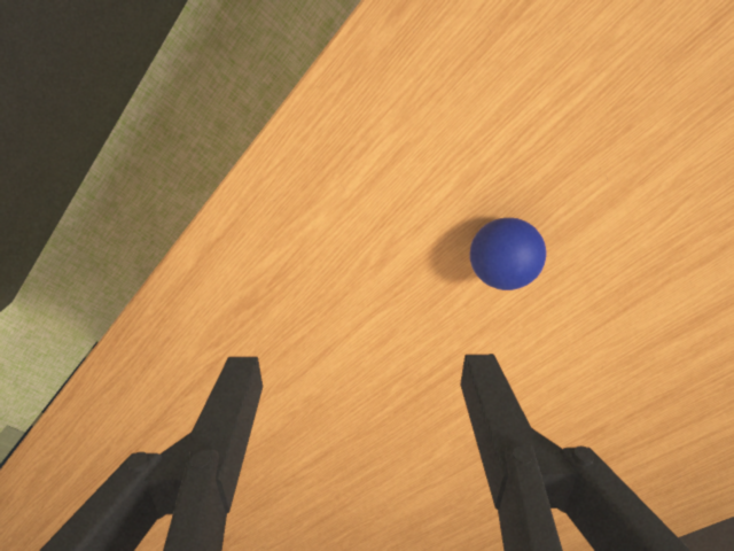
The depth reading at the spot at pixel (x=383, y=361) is 20.7 in.
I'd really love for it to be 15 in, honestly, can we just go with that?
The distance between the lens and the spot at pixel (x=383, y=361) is 20.7 in.
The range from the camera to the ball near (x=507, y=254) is 14.5 in.
